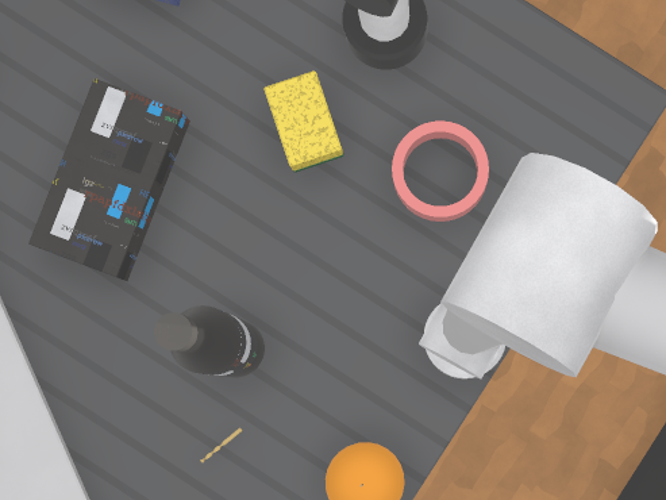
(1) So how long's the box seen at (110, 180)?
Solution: 6.9 inches end to end.
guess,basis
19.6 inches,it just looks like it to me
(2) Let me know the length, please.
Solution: Somewhere around 6.9 inches.
